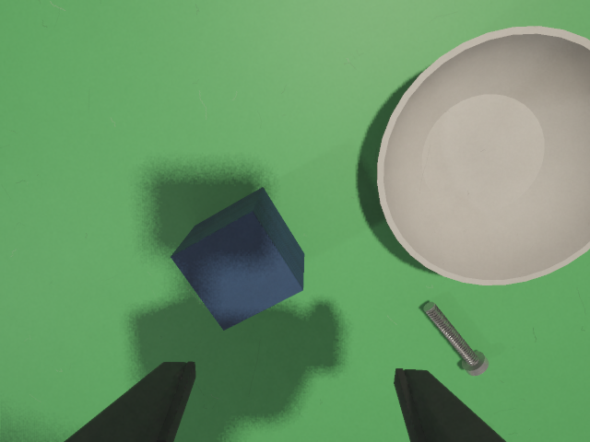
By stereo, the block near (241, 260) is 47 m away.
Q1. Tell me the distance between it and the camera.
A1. Roughly 0.21 m. The 47 m figure must have the wrong number or unit.

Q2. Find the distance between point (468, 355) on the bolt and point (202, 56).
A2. approx 0.23 m

